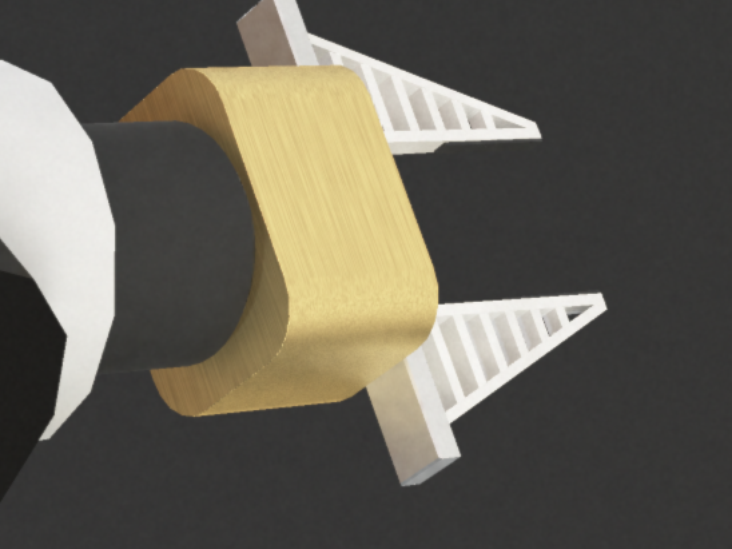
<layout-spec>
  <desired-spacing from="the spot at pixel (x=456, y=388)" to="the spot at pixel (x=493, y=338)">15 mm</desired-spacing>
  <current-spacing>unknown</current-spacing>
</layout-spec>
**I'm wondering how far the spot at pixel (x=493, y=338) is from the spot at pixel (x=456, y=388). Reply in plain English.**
It comes to 19 mm.

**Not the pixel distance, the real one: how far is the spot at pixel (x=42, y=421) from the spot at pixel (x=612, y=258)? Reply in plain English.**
I'd say 1205 mm.

